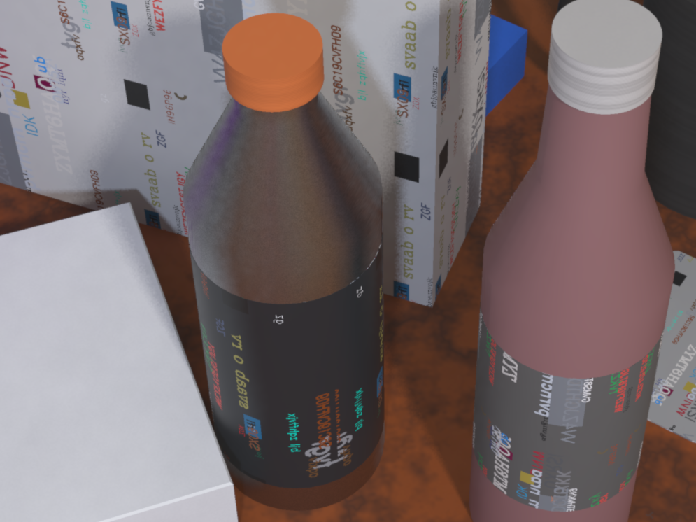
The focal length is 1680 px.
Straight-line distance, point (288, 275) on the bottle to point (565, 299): 9 cm.
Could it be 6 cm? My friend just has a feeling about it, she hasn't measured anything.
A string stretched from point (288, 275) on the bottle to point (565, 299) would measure 9 cm.
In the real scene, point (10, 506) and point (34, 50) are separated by 19 cm, point to point.
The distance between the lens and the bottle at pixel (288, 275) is 53 cm.
